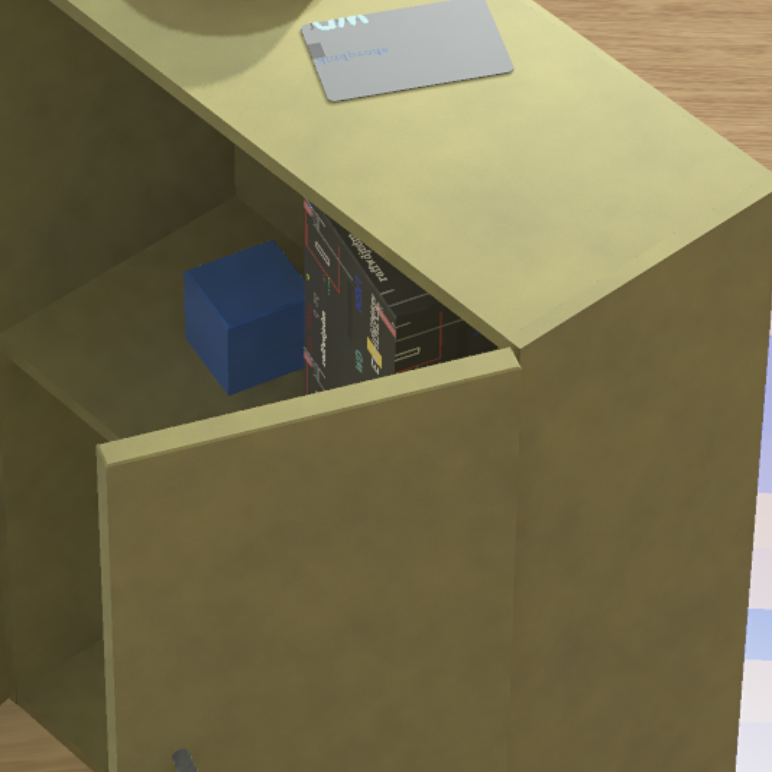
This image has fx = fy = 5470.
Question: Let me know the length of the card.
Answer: 0.3 feet

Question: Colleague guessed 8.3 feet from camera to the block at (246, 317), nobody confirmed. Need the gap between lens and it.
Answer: 8.6 feet

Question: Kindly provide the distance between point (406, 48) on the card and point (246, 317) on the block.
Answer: 0.8 feet

